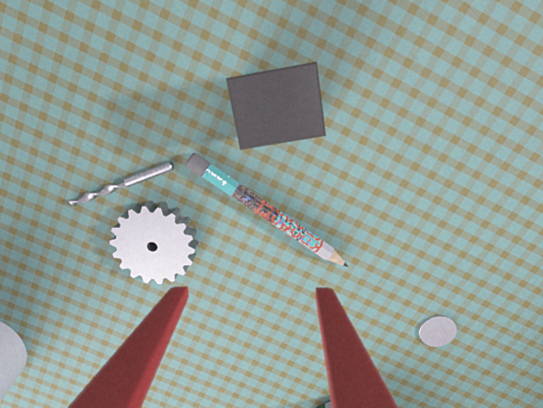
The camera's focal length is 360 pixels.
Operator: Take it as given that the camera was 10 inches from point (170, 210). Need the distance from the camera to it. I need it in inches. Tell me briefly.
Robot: It's 10 inches away.
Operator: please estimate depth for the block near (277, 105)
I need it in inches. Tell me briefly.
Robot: The depth is 7 inches.
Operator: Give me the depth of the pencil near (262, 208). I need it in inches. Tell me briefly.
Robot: 9.5 inches.
